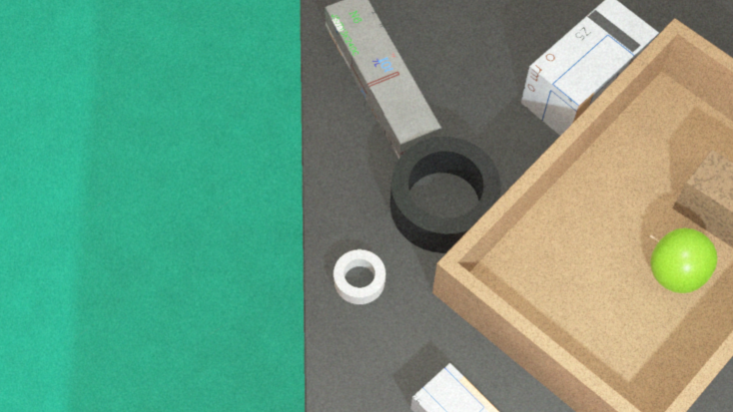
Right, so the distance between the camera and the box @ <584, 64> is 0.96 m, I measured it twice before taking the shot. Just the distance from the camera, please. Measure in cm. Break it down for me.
Depth: about 96.0 cm, as given
Answer: 96.0 cm
